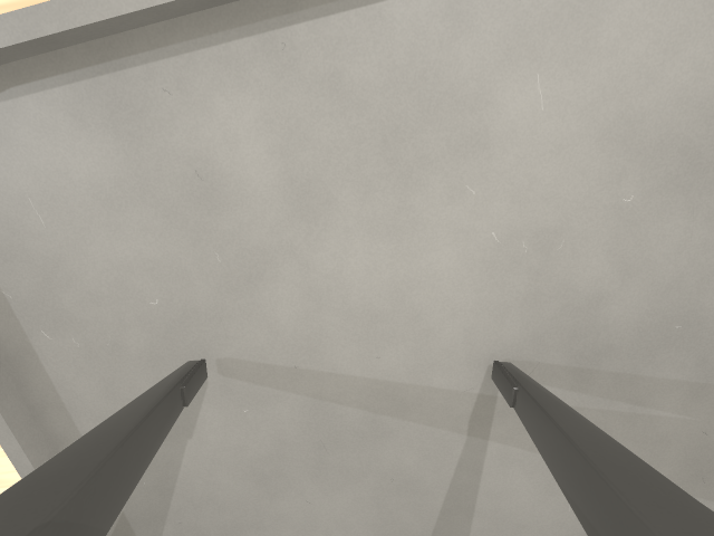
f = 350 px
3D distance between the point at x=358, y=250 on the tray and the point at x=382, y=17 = 69 mm
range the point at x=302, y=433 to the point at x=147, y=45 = 143 mm
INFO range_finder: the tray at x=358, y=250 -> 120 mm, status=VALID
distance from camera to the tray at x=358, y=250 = 120 mm
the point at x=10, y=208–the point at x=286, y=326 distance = 98 mm
